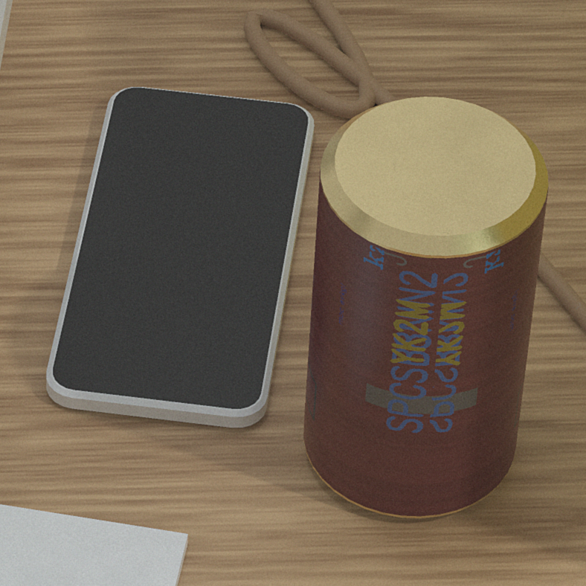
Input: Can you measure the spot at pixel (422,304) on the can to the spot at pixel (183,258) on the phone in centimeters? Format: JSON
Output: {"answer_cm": 15.4}
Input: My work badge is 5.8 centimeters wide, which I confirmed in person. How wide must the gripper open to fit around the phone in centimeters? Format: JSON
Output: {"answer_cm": 7}
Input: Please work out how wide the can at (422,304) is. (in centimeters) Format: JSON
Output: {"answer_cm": 6.5}
